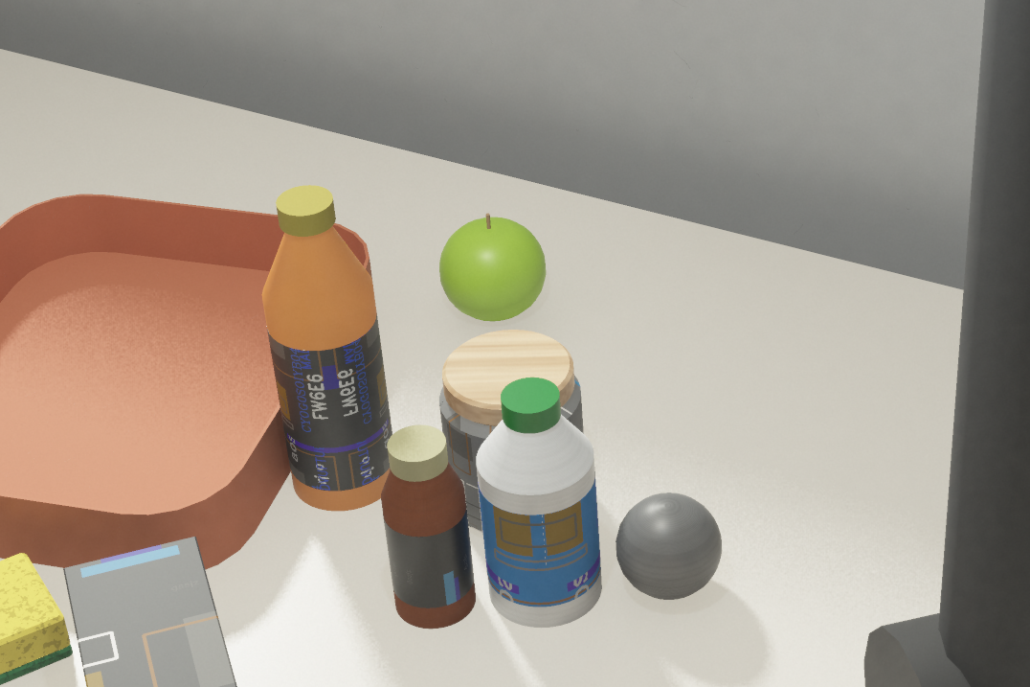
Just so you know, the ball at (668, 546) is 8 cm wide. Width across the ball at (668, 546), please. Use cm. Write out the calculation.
Actual span = 8.0 cm (as stated)
Answer: 8.0 cm
